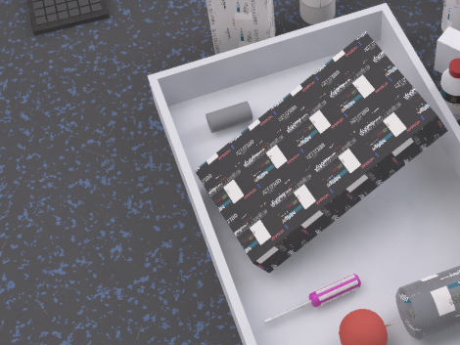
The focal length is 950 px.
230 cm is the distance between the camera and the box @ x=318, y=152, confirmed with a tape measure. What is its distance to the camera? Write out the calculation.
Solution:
Depth ≈ 230.0 cm (as stated)
Answer: 230.0 cm
